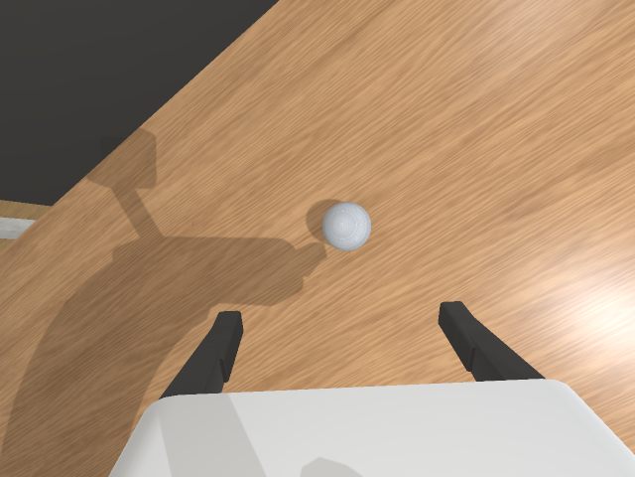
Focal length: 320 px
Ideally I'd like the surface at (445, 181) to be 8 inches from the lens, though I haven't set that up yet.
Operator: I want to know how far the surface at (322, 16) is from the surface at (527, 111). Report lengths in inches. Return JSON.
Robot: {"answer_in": 8}
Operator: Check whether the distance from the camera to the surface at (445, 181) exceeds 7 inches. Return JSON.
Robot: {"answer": true}
